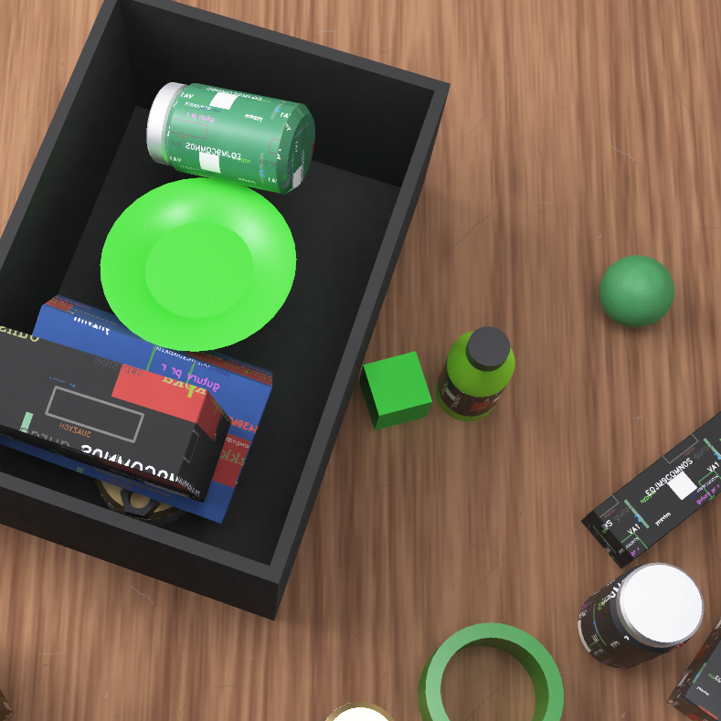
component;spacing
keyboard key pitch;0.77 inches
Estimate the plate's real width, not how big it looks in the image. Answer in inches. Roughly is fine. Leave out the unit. 5
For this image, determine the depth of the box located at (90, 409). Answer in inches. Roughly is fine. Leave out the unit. 35
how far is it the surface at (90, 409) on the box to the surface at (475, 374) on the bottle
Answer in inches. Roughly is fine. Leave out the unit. 12
